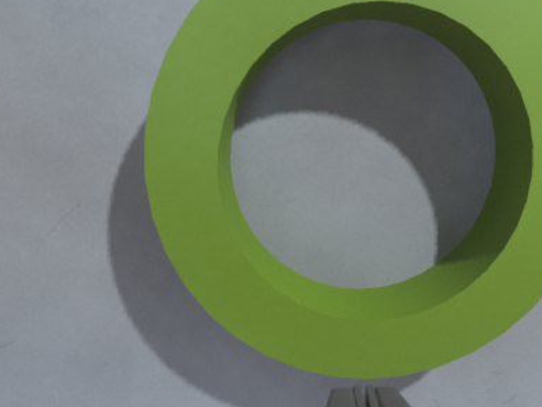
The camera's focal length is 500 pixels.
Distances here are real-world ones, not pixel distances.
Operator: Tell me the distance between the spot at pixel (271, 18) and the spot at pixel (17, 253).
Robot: 101 mm
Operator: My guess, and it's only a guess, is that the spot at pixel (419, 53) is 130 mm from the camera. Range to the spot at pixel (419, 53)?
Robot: 136 mm
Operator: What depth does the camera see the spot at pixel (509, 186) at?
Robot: 129 mm
